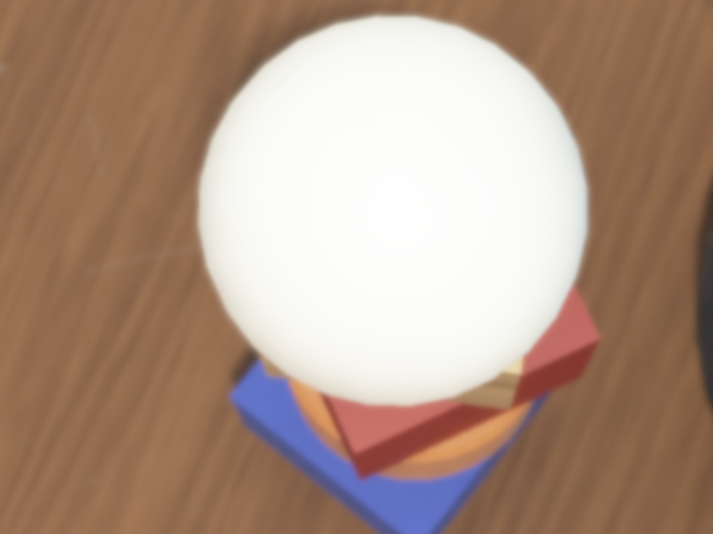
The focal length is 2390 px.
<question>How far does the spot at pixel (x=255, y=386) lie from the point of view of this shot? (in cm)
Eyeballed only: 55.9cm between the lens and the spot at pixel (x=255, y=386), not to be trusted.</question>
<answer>37.9 centimetres</answer>
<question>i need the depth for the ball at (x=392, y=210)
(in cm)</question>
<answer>24.2 centimetres</answer>
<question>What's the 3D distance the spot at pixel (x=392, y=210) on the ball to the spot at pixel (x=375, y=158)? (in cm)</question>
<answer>0.6 centimetres</answer>
